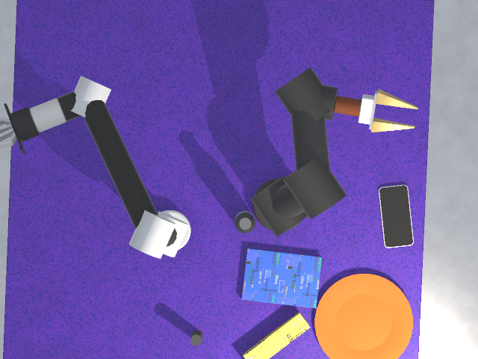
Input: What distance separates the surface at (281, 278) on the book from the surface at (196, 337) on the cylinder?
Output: Roughly 0.27m.
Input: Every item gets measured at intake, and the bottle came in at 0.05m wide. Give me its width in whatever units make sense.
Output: That's given as 0.05m.
